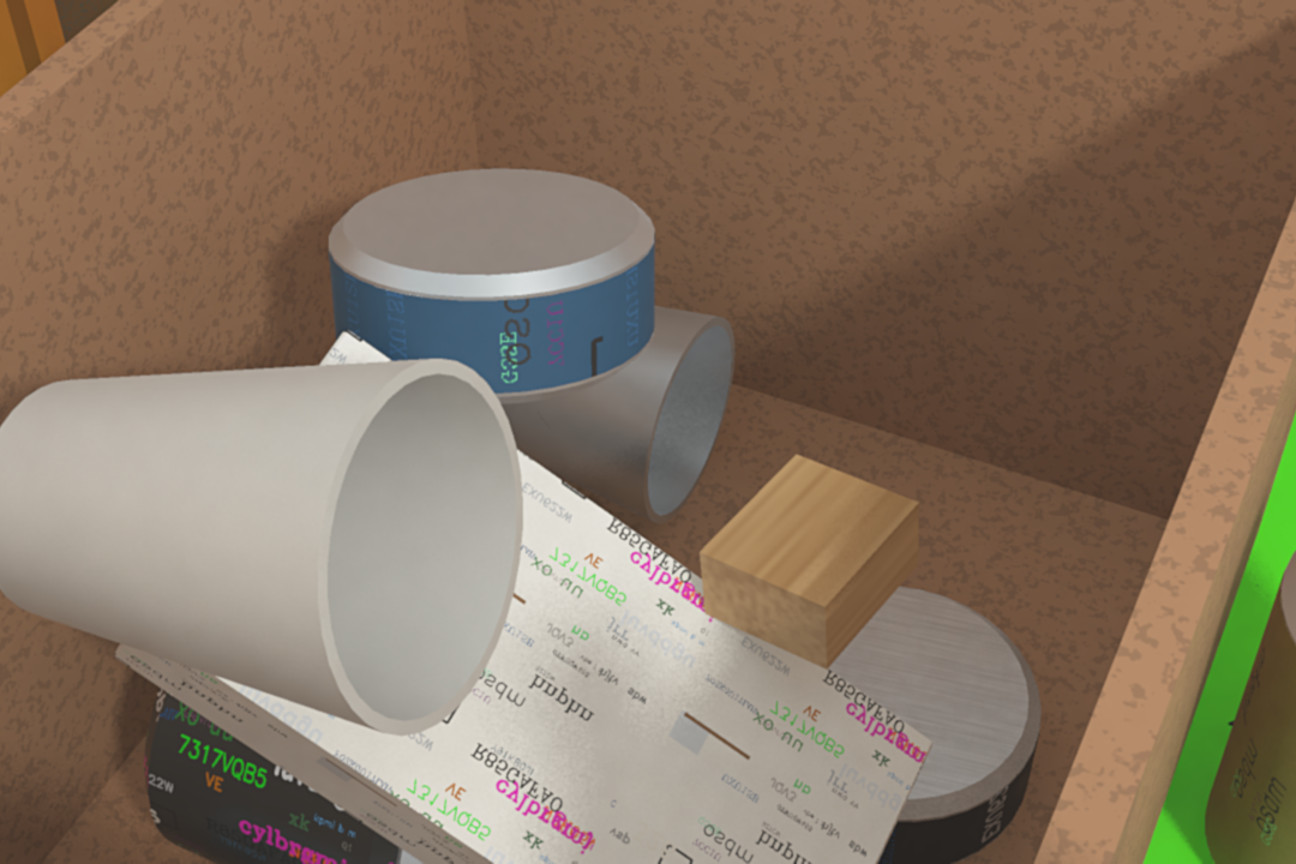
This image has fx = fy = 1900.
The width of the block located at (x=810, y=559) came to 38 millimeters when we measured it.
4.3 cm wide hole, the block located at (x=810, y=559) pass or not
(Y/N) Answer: Y.
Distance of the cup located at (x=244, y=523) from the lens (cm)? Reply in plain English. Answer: The depth is 30.9 cm.
